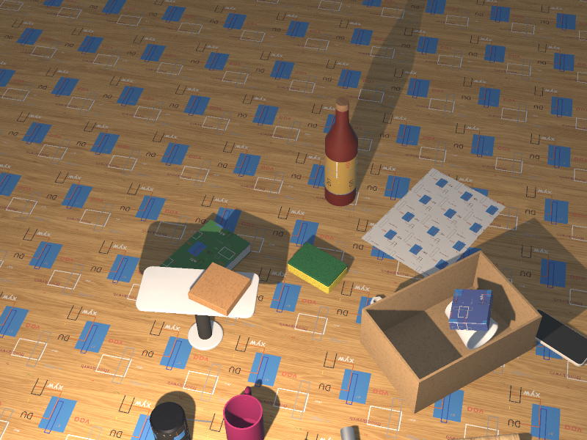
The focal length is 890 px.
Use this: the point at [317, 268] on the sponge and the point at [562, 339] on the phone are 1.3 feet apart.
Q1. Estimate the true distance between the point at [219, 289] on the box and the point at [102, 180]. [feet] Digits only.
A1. 1.5

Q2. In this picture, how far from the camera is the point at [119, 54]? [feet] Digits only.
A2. 6.1

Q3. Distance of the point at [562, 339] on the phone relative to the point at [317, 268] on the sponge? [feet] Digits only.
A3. 1.3

